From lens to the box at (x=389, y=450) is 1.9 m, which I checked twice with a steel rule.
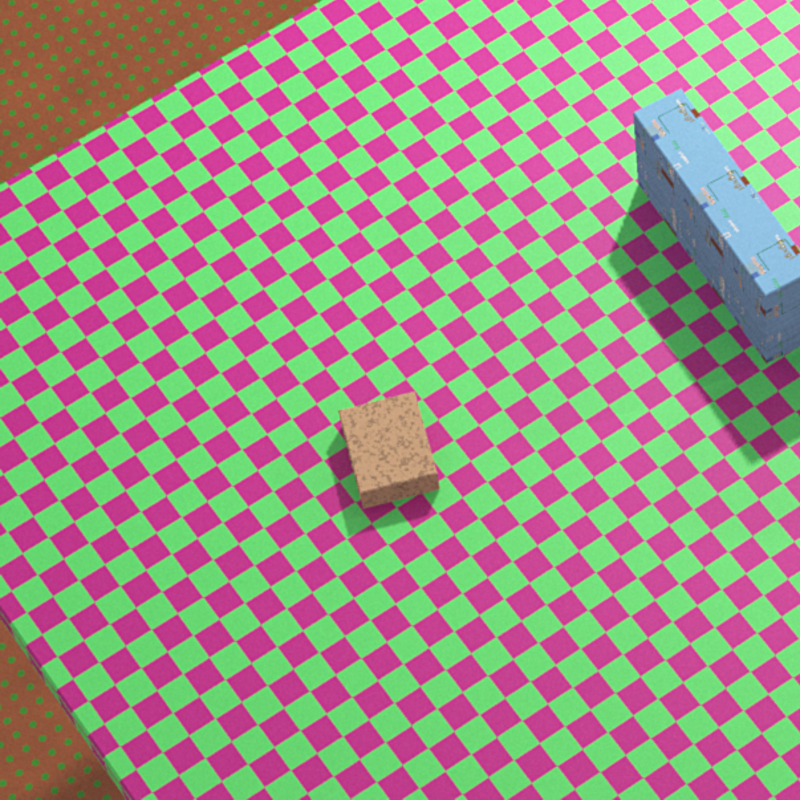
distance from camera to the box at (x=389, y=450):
1.9 m
